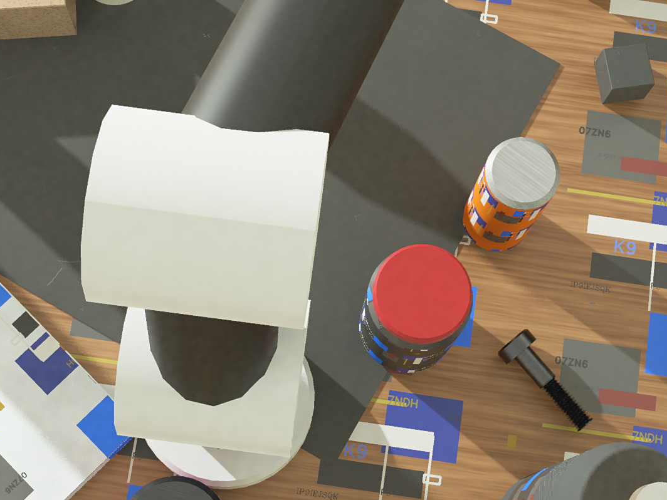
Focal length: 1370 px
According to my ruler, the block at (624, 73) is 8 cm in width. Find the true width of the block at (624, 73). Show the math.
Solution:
Actual size = 8.0 cm (as stated)
No estimate is needed, so the answer is 8.0 cm.
